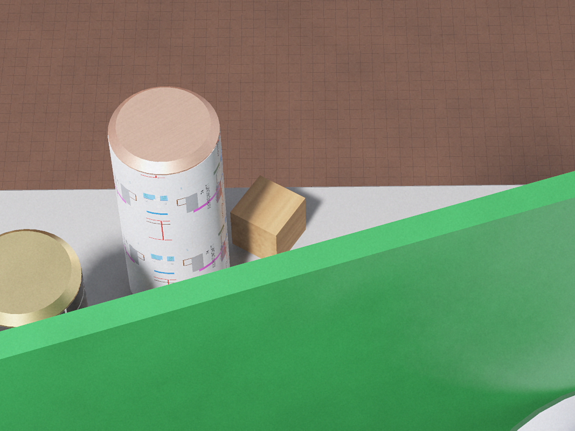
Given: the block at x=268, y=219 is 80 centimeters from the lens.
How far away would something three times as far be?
240 centimeters.
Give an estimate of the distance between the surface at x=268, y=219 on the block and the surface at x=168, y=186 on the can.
8.7 centimeters.
